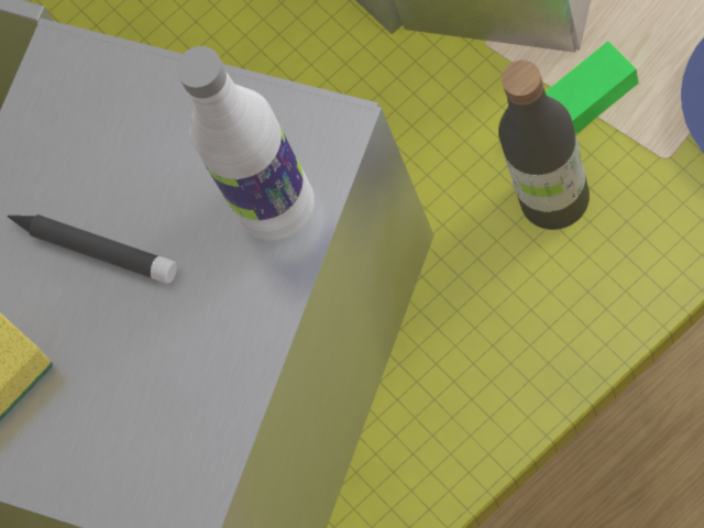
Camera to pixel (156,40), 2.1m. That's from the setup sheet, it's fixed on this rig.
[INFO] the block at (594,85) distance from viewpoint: 2m
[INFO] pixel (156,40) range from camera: 2.1m
